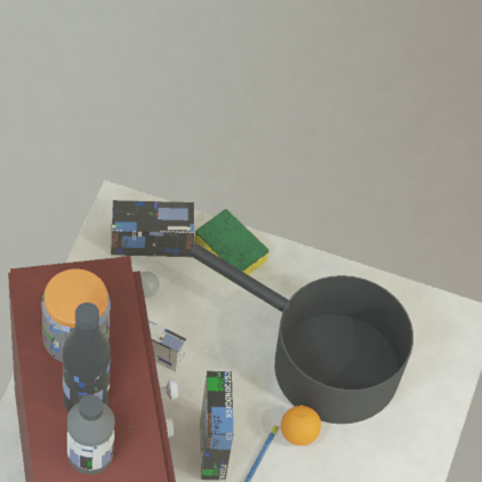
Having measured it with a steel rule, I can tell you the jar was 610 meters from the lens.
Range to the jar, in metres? That 610 meters doesn't fit this picture. I'd estimate 2.39 meters.
